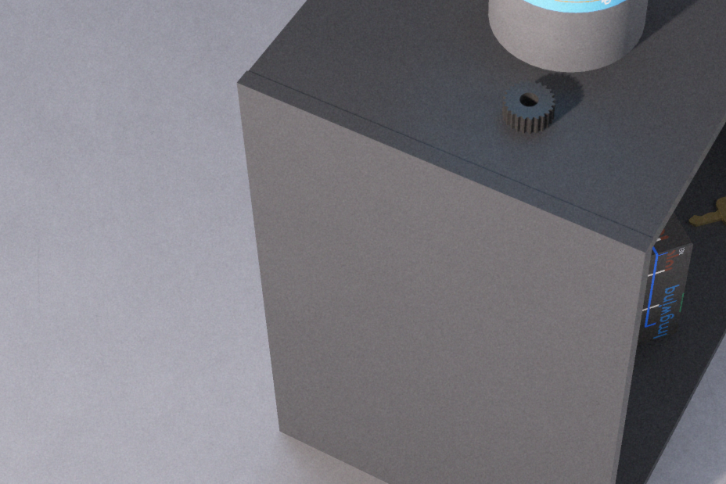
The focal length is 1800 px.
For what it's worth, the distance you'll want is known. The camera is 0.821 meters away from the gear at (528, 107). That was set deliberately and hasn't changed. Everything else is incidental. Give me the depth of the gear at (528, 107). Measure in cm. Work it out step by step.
Distance = 82.1 cm (your figure)
Answer: 82.1 cm
